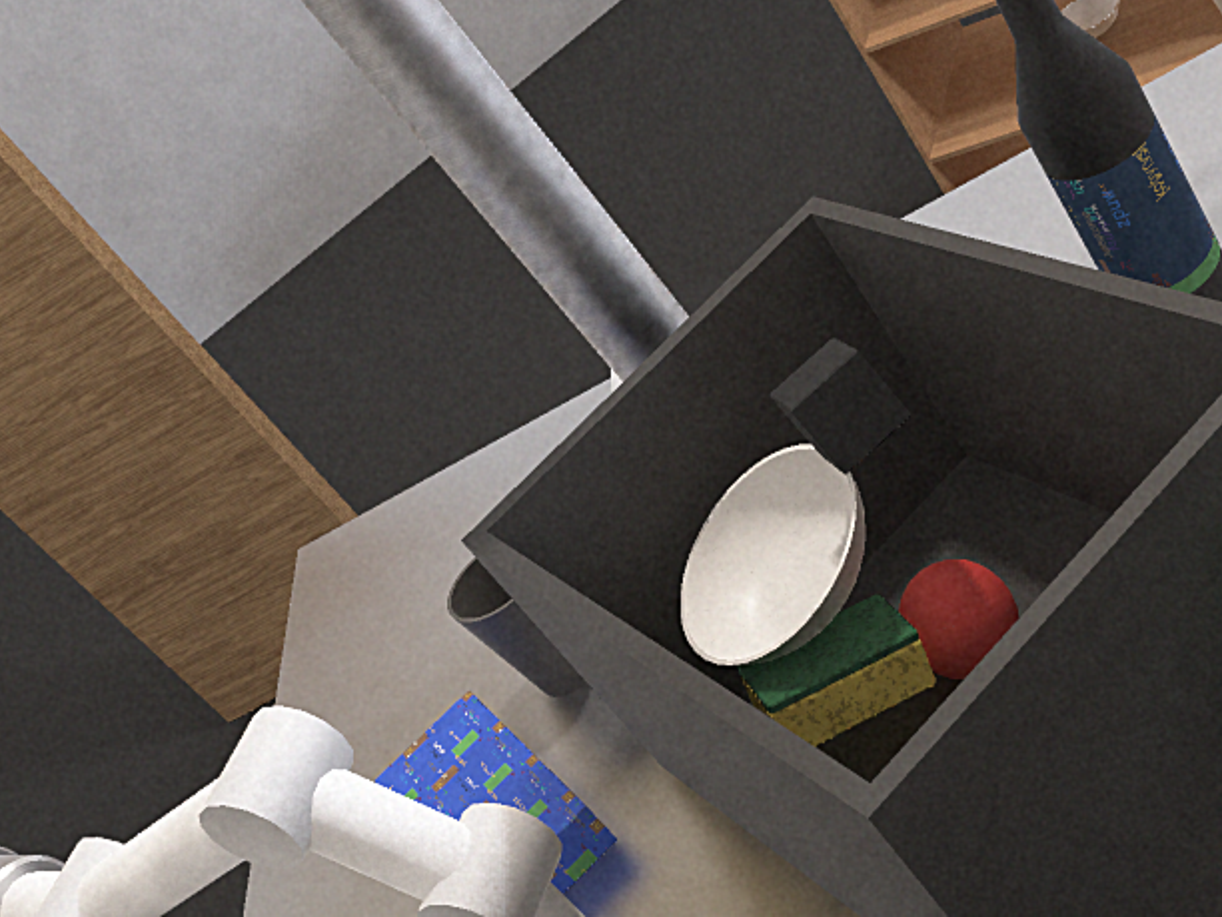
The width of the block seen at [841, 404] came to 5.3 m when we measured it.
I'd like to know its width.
About 5.3 cm, going by the photo. Is 5.3 m a typo?

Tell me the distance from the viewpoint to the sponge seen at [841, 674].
107.6 cm

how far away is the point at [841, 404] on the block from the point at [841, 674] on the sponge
14.9 cm

